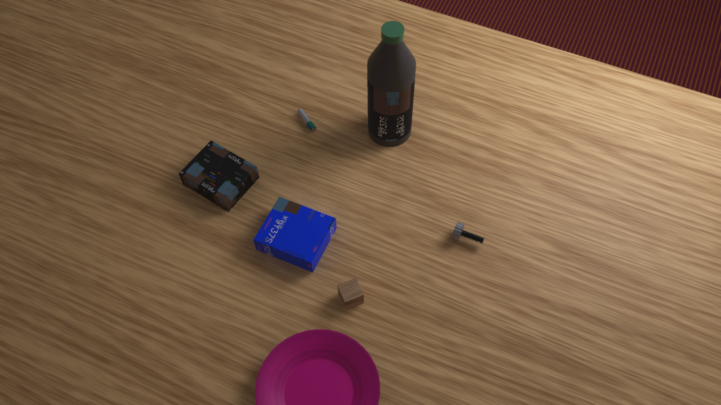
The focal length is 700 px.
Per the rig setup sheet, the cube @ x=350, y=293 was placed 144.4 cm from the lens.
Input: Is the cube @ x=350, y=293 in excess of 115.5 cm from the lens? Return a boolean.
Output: true
